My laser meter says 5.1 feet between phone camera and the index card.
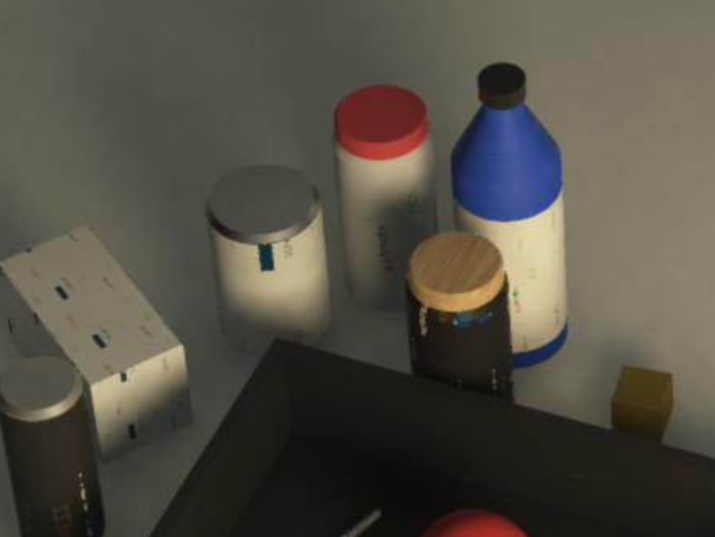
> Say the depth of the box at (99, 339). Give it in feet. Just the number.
7.9
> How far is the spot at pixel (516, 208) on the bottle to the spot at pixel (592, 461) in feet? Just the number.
0.5
